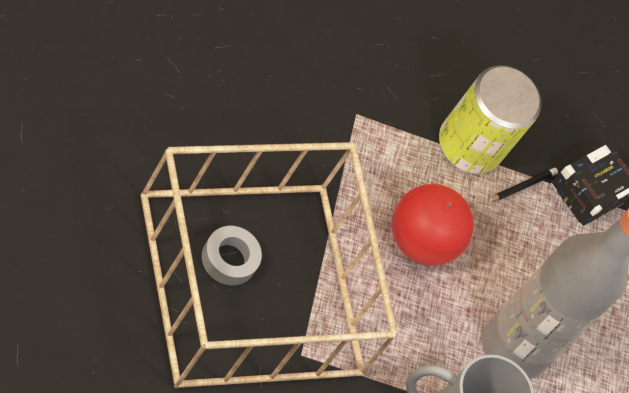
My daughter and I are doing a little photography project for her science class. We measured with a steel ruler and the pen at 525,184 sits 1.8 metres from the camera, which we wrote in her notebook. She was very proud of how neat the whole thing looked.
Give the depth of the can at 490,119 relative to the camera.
Measured from the camera, the can at 490,119 is 1.73 metres away.
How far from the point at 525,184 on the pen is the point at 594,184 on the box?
Going straight from the point at 594,184 on the box to the point at 525,184 on the pen covers 0.05 metres.
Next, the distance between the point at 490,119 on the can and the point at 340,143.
The distance from the point at 490,119 on the can to the point at 340,143 is 0.12 metres.
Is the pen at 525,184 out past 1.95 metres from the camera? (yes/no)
No
